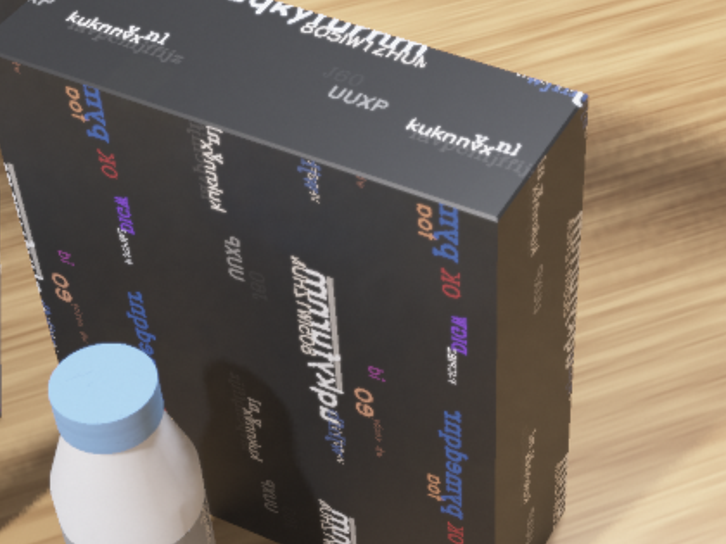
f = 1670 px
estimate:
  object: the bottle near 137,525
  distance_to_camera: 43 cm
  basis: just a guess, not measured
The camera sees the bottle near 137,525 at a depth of 48 cm.
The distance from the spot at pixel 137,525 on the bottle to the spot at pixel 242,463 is 8.5 cm.
